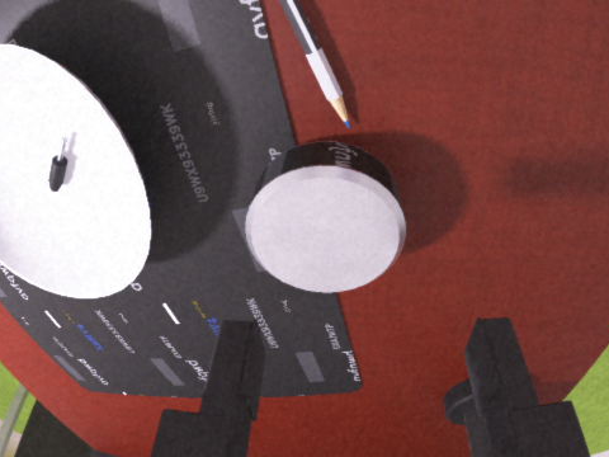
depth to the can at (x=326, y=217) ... 192 mm.
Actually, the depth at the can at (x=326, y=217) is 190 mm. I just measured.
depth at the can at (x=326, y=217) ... 190 mm.
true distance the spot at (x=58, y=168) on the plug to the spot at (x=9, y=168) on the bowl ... 60 mm.
